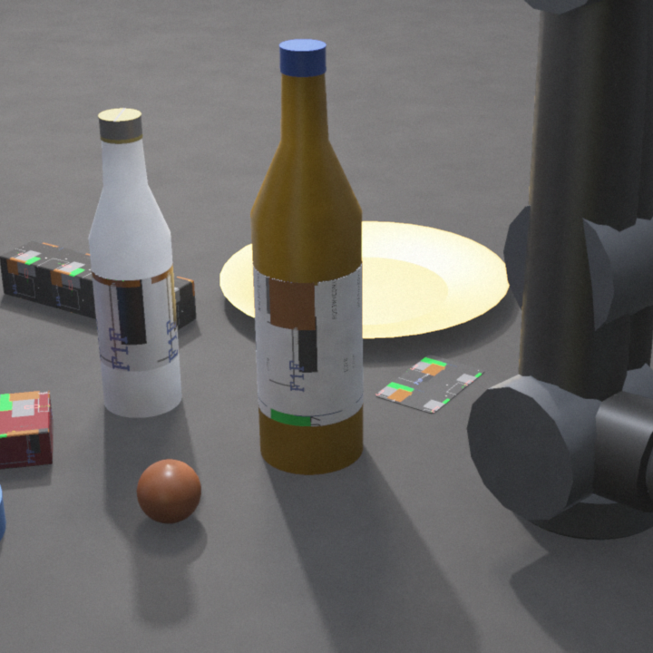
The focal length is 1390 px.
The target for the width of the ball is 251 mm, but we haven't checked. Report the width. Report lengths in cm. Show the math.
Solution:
Distance ≈ 91.6 cm
Edge pixels: (137, 492), (200, 492)
Size in the image = 200 − 137 = 63 px
Physical size = distance × size in the image / focal length = 91.6 × 63 / 1390 = 4.2 cm
